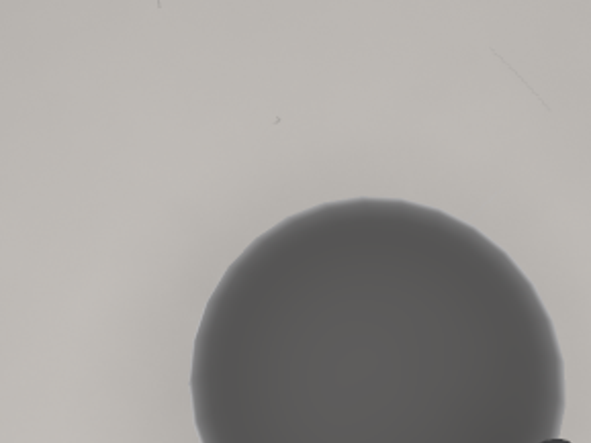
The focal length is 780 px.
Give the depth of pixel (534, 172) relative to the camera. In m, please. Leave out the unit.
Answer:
0.191
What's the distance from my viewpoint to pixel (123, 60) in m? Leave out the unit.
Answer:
0.202
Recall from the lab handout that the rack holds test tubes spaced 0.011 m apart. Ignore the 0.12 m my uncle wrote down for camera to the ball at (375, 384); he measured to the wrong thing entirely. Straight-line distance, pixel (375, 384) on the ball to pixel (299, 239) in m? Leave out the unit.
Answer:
0.028
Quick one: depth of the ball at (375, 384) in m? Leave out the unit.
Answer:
0.112
